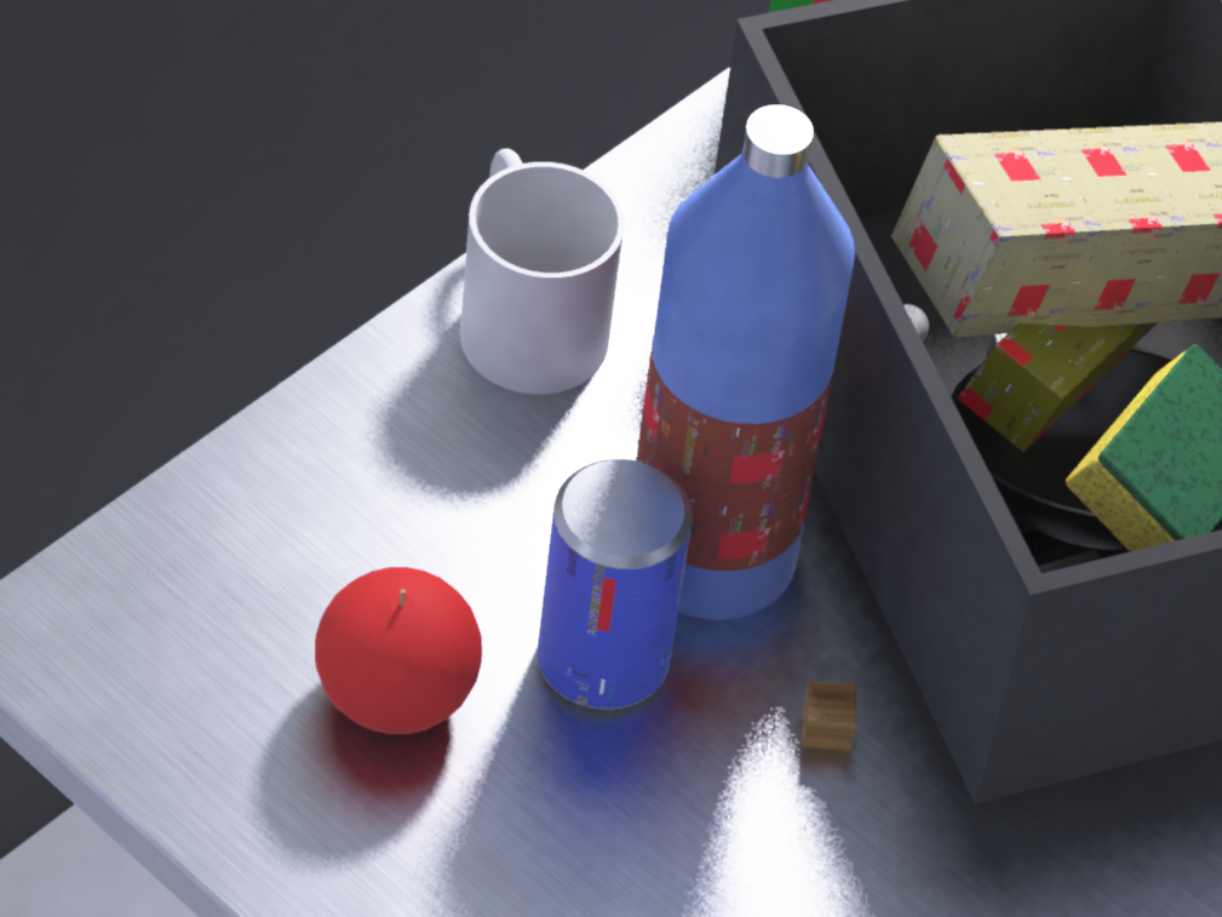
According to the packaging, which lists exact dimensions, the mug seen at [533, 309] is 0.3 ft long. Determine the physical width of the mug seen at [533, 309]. 0.2 ft
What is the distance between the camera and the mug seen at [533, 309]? Depth: 5.3 ft.
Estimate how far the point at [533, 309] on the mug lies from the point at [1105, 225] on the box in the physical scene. It comes to 0.7 ft.
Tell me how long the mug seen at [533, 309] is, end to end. It's 0.3 ft long.
